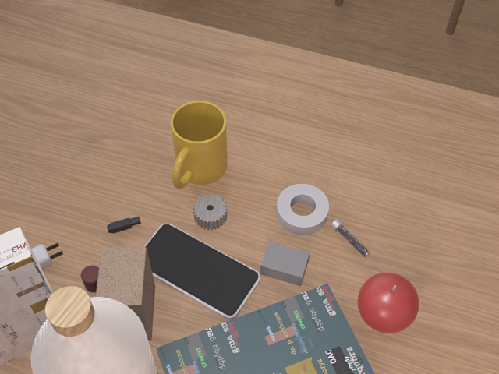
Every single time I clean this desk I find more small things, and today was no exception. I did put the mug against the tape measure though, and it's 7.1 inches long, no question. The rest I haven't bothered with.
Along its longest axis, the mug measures 7.1 inches.
